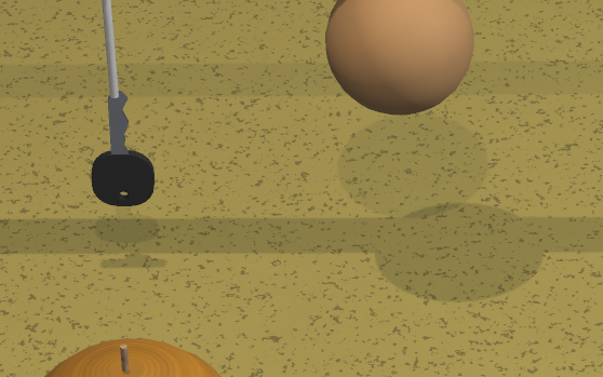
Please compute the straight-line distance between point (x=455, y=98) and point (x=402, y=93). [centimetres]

Approx. 18.4 cm.

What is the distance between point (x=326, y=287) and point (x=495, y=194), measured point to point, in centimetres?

Approx. 9.3 cm.

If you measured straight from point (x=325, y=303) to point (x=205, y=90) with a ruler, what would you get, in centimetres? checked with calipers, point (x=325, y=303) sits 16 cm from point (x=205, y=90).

16 cm.

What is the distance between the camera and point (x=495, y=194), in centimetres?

Approx. 128.2 cm.

